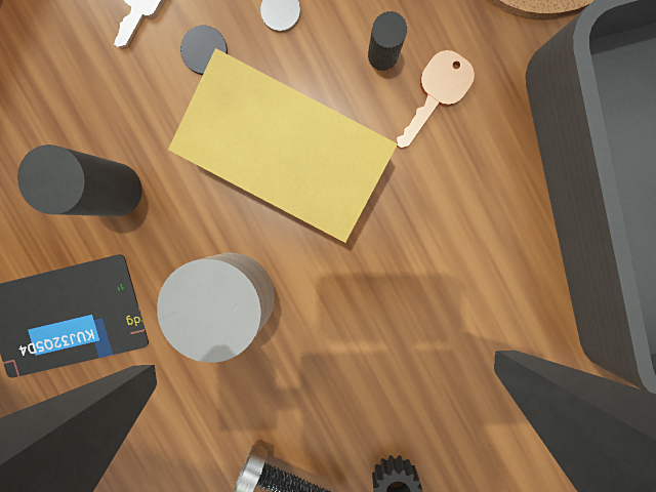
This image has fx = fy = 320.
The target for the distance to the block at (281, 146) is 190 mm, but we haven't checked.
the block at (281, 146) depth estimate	144 mm
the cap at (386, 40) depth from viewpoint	144 mm
